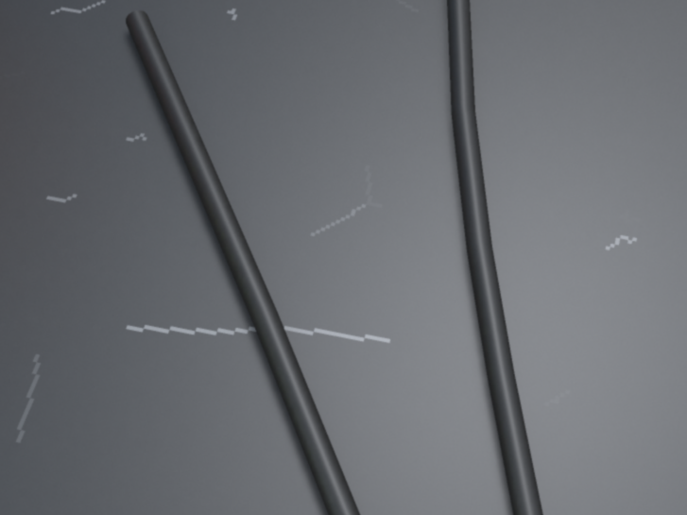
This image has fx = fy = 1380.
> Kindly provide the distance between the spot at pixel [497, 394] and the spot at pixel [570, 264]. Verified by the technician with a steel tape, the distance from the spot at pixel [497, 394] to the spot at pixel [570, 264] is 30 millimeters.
30 millimeters
